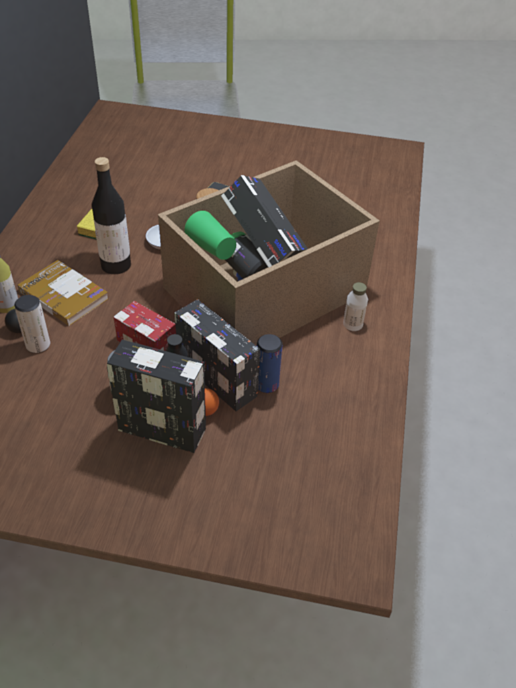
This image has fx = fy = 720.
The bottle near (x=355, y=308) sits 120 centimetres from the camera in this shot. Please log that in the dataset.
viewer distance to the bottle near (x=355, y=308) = 120 centimetres
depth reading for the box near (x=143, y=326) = 115 centimetres
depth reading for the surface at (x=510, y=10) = 326 centimetres
